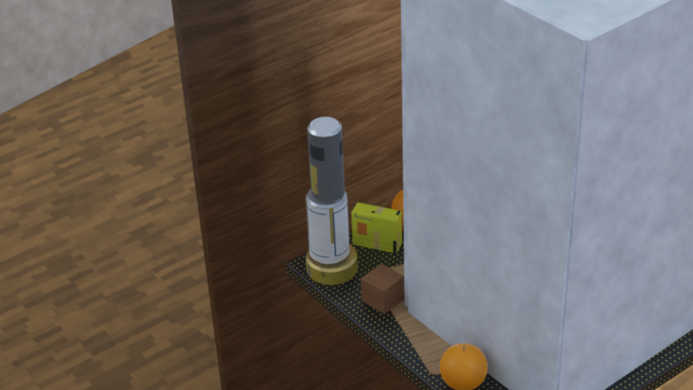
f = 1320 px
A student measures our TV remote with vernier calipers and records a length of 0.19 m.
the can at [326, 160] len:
0.14 m
